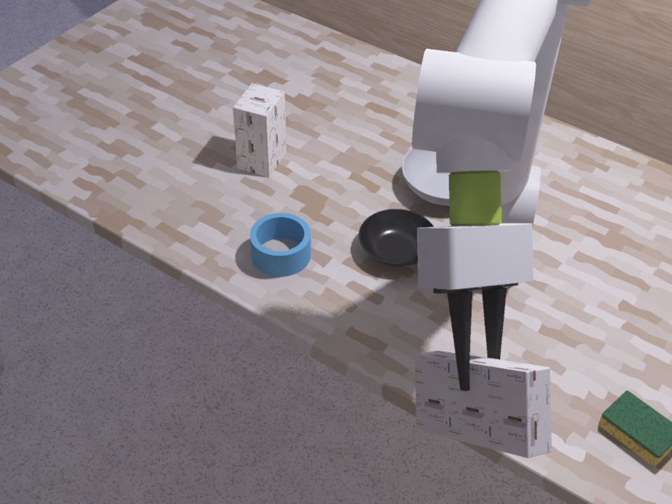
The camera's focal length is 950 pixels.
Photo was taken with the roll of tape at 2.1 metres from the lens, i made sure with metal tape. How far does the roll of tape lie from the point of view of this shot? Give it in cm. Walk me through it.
Depth = 210.0 cm (given)
There's nothing to calculate: the depth is 210.0 cm.
